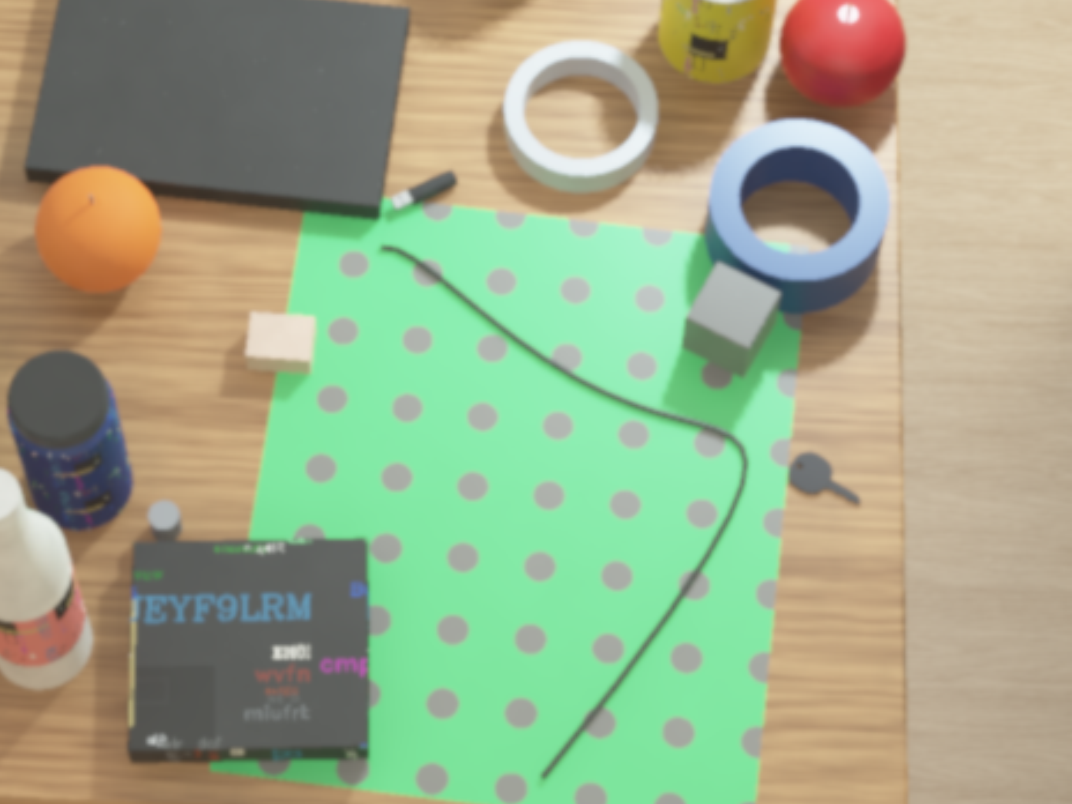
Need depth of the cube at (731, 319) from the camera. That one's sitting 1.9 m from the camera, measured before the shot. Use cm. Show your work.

Distance = 190.0 cm (as stated)
Answer: 190.0 cm
